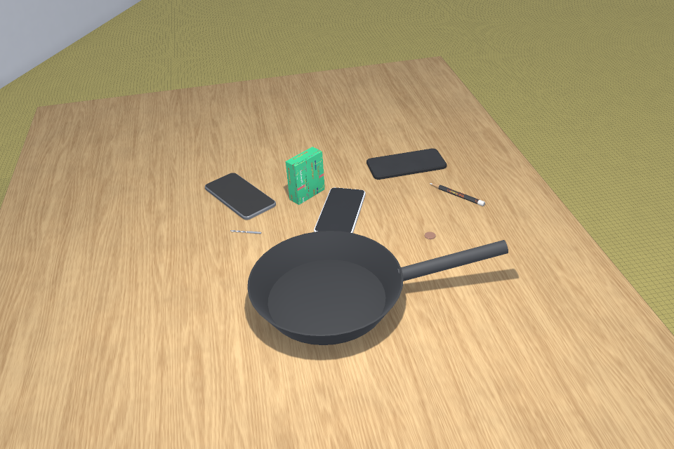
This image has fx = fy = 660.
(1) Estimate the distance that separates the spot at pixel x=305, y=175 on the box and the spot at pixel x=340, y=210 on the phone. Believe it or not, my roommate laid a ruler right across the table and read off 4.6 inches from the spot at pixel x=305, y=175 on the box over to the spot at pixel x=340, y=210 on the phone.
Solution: From what you told me, 4.6 inches.
